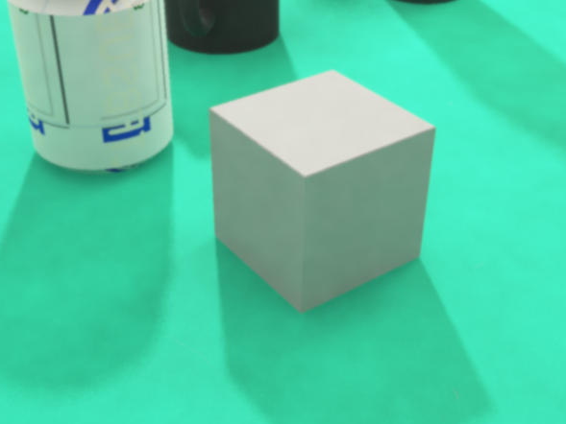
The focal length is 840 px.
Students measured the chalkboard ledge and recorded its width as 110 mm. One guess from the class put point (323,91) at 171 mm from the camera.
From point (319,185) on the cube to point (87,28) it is 120 mm.
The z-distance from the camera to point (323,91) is 306 mm.
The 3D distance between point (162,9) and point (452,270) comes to 159 mm.
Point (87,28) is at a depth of 320 mm.
